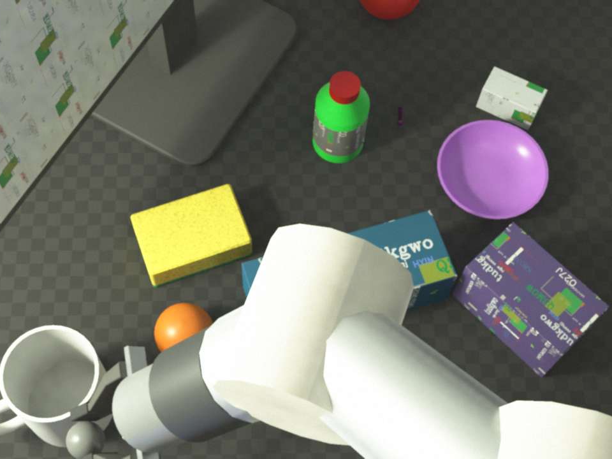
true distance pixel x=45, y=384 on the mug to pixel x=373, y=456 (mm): 498
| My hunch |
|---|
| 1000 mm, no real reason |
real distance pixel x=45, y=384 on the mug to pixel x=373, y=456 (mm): 498
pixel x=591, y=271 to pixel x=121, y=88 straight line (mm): 529
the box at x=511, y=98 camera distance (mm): 1068
